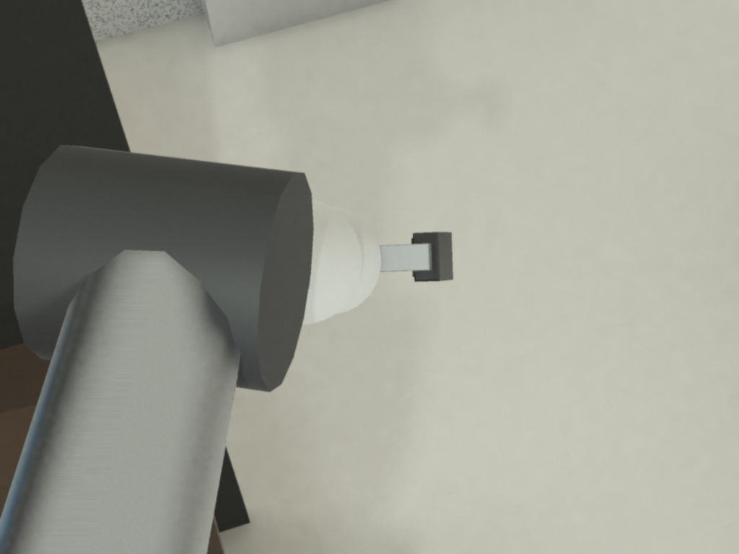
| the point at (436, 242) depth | 0.7 m |
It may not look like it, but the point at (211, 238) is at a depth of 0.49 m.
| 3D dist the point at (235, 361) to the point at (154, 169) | 0.09 m |
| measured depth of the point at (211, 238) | 0.49 m |
